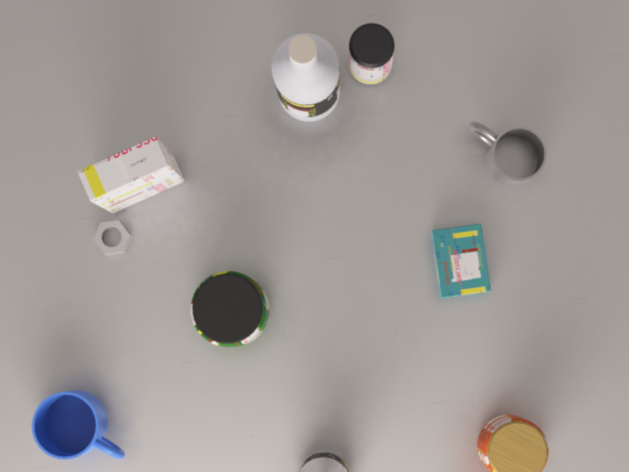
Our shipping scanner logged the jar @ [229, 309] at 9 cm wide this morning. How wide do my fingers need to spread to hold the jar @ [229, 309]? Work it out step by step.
Real size ≈ 9.0 cm (given)
Answer: 9.0 cm
